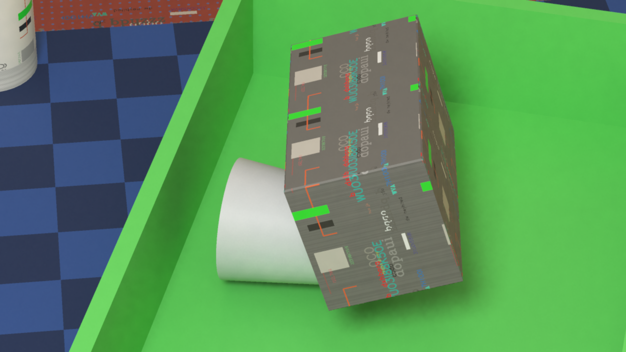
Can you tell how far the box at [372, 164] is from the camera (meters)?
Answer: about 1.036 m
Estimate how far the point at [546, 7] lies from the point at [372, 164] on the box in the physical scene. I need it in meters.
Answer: about 0.249 m
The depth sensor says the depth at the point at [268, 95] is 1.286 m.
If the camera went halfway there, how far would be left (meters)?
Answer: 0.643 m
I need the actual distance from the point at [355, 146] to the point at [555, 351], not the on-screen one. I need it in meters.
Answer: about 0.167 m
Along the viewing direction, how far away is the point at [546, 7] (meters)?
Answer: about 1.235 m
